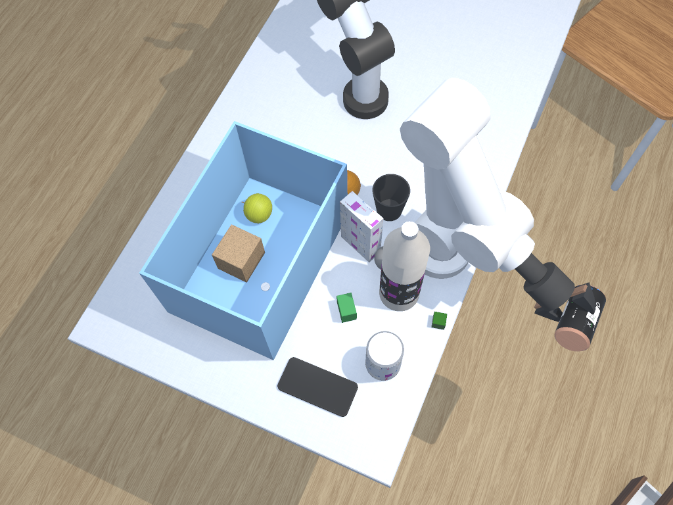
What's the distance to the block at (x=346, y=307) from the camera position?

1.44 m

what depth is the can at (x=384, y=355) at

1.33 m

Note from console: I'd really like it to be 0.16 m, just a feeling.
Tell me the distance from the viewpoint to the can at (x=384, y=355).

1.33 m

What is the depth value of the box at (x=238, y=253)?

1.46 m

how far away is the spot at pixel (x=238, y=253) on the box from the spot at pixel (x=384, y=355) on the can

0.38 m

